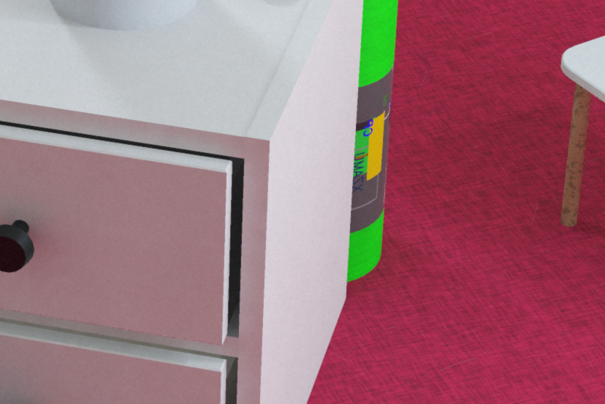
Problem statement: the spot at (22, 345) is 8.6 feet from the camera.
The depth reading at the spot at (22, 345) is 8.6 feet.
